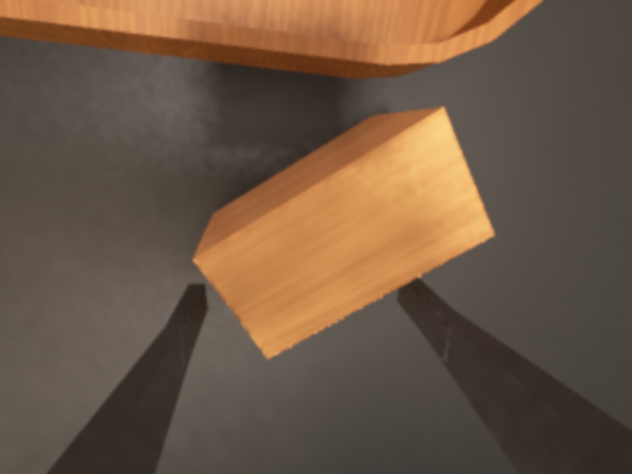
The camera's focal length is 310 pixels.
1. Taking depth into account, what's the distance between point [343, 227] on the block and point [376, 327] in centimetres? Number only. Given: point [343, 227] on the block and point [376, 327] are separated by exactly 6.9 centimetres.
6.9
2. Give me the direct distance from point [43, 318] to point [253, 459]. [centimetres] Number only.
10
